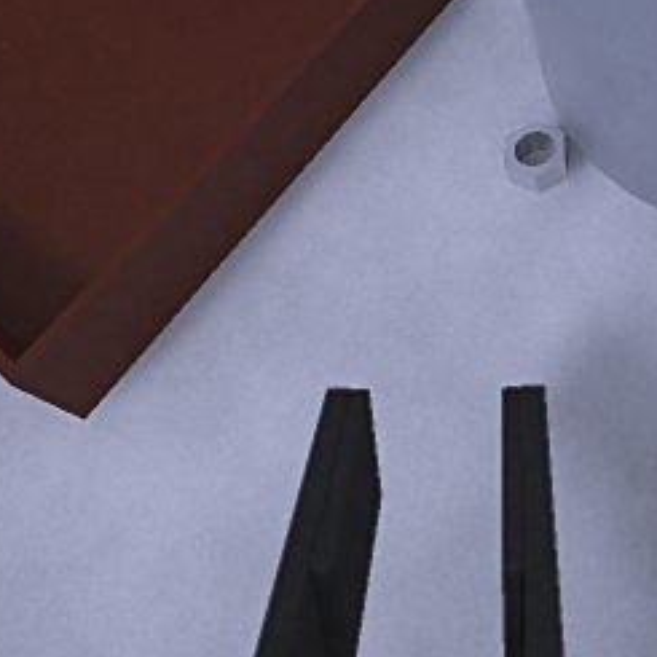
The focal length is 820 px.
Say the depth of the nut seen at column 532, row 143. 0.168 metres.
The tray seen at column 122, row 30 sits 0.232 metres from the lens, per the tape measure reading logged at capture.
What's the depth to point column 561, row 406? It's 0.148 metres away.
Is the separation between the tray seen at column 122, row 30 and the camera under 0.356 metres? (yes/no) Yes
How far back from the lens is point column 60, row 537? 0.178 metres.
